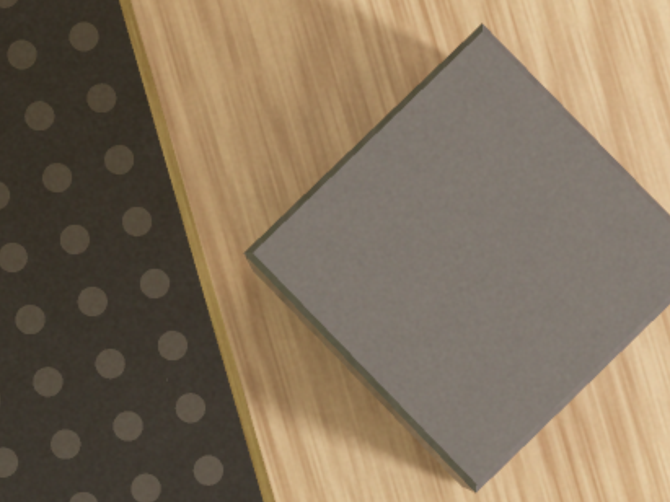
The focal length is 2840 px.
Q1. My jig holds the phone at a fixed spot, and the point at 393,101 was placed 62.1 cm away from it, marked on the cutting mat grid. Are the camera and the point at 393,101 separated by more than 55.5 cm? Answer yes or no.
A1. yes

